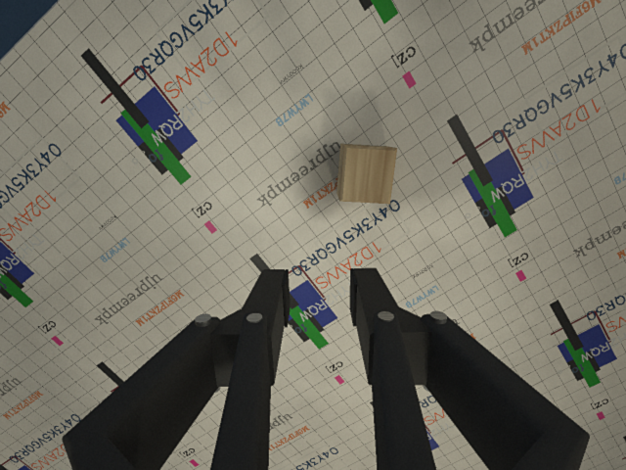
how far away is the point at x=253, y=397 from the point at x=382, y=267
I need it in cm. 16.7 cm
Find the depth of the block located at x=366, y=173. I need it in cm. 17.3 cm
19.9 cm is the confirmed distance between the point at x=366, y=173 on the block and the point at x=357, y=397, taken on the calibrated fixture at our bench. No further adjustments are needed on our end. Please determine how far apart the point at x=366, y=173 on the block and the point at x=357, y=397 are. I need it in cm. 19.9 cm
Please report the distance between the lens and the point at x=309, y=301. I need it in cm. 25.1 cm
